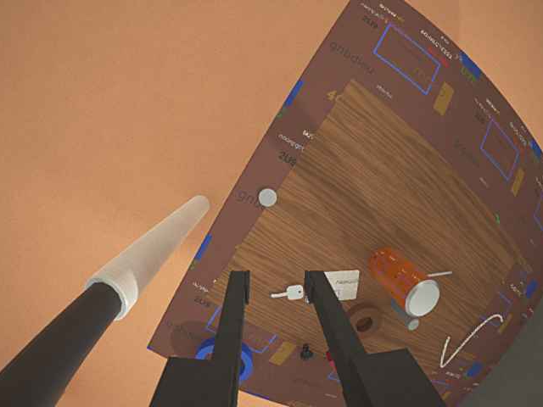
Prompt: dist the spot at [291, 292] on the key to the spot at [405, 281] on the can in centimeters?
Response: 18 cm

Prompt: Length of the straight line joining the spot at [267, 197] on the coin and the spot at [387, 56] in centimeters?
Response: 29.1 cm

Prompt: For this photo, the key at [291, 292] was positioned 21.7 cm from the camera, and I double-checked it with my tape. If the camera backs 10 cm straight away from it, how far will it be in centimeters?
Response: 31.7 cm

